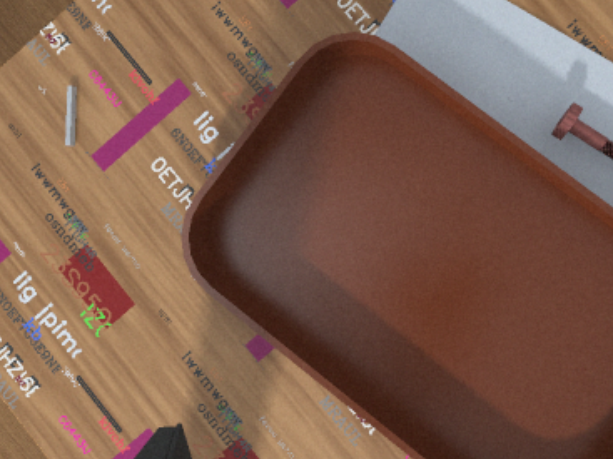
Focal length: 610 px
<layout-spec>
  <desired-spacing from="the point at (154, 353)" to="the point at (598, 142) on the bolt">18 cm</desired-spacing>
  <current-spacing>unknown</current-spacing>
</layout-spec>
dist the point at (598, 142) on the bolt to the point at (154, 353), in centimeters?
approx. 32 cm
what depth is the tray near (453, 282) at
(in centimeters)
approx. 39 cm
